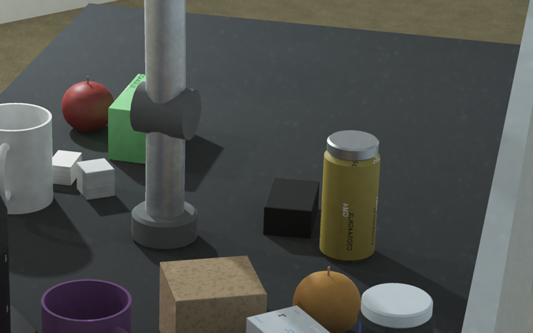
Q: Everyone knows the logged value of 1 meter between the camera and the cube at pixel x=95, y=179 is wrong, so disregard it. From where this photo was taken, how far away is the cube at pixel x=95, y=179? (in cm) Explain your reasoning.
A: Actual size ≈ 4.9 cm
Endpoints: (76, 181), (114, 176)
Size in pixels = sqrt((114 - 76)^2 + (181 - 176)^2) = 38 px
Focal length ≈ 1740 px
Distance = focal length * actual size / size in pixels = 1740 * 4.9 / 38 = 224.4 cm
